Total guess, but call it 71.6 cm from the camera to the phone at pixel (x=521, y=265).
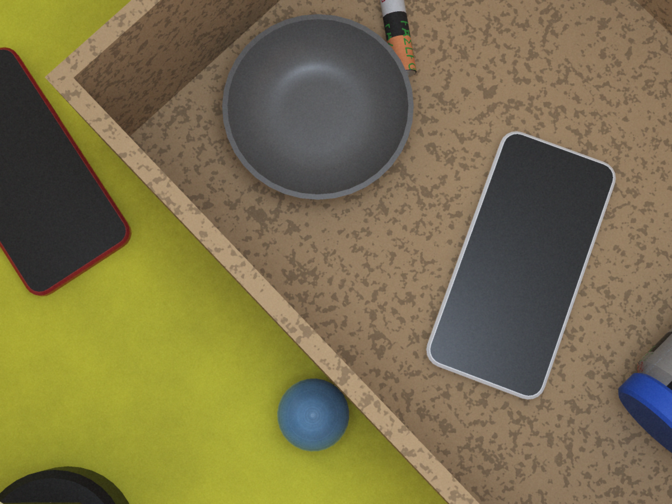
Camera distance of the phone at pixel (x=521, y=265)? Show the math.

Actual size ≈ 14.5 cm
Endpoints: (479, 382), (564, 147)
Size in the image = √((564 - 479)² + (382 - 147)²) = 250 px
Focal length ≈ 990 px
Distance = focal length × actual size / size in the image = 990 × 14.5 / 250 = 57.4 cm
